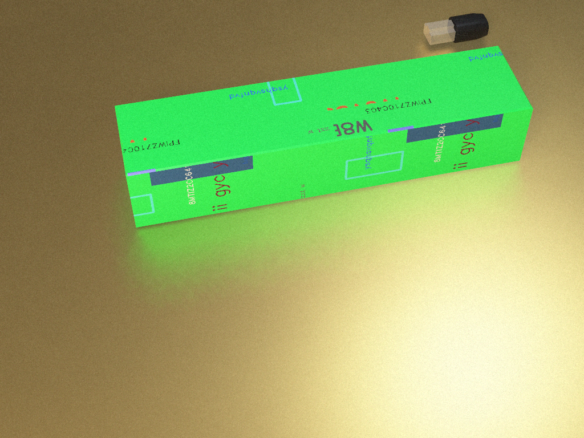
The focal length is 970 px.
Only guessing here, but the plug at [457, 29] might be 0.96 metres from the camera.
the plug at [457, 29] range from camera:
0.551 metres
